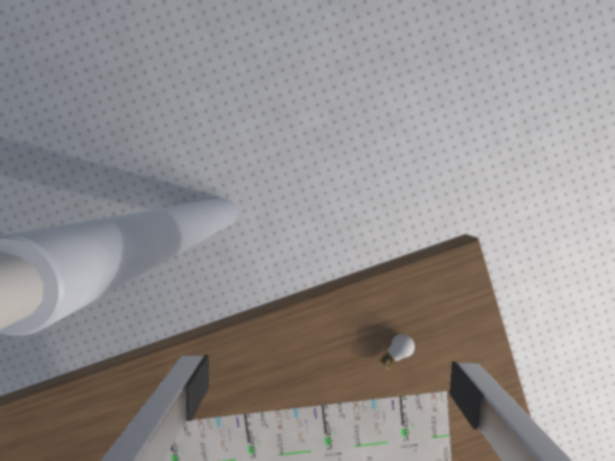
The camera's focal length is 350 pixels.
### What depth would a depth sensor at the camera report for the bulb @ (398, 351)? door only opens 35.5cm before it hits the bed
31cm.

